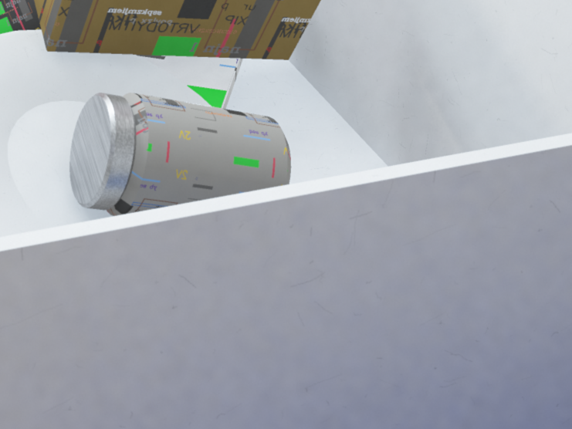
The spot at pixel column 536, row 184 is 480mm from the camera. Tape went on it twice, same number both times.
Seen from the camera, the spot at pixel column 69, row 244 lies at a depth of 407mm.
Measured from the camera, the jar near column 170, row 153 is 594mm away.
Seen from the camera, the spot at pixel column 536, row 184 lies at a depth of 480mm.
